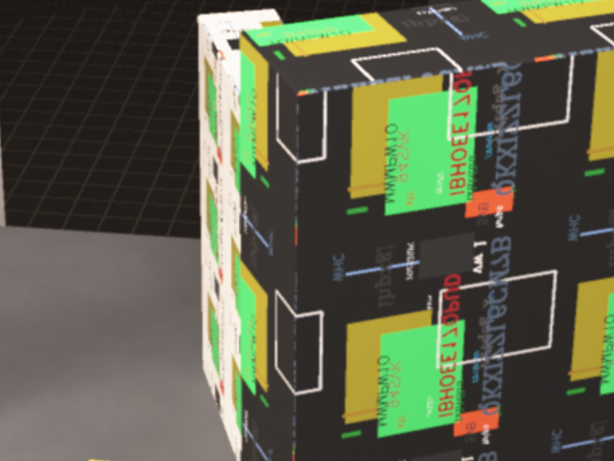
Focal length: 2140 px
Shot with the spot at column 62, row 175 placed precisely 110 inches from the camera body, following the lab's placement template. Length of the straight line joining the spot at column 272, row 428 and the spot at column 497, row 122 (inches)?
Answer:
5 inches
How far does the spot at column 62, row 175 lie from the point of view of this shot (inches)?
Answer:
110 inches
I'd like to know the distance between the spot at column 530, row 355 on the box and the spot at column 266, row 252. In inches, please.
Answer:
3.7 inches
